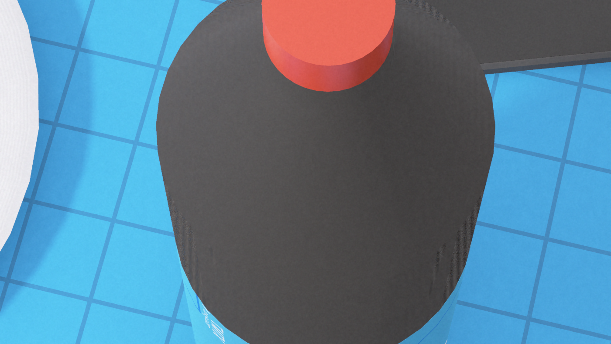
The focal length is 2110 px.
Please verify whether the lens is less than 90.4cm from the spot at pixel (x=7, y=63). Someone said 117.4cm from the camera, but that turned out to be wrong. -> Yes.
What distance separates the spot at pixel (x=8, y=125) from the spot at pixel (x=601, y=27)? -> 22.6cm.
